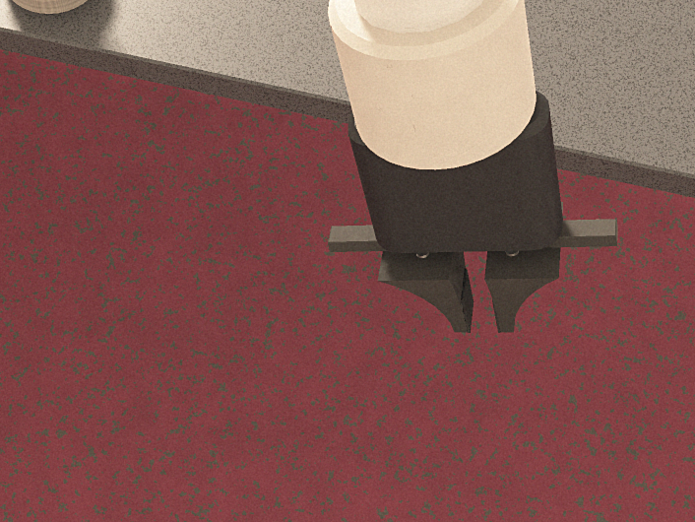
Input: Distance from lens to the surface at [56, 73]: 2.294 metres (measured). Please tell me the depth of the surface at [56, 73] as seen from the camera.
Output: I'll go with the given 2.294 metres.
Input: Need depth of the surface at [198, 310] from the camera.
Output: The camera is 2.125 metres from the surface at [198, 310].
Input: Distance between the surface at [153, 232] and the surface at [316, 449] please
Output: I get 0.429 metres.
